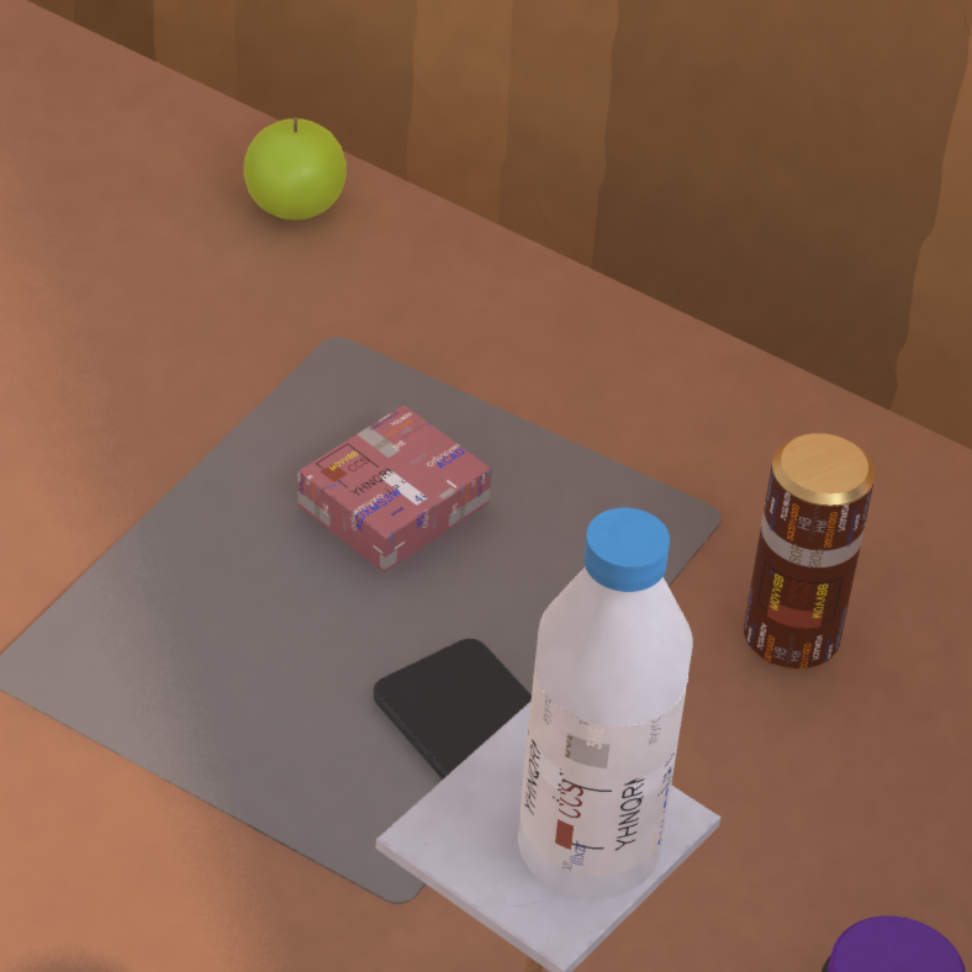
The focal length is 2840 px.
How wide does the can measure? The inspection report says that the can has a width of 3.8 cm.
3.8 cm.
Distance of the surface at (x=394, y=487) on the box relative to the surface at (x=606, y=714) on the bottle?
41 cm.
